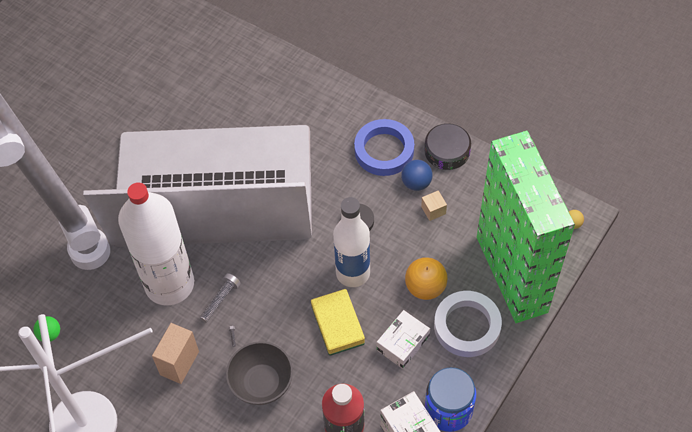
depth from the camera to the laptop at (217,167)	2.12 metres.
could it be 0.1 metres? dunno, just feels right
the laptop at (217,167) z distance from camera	2.12 metres.
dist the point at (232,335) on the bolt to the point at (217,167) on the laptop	0.34 metres.
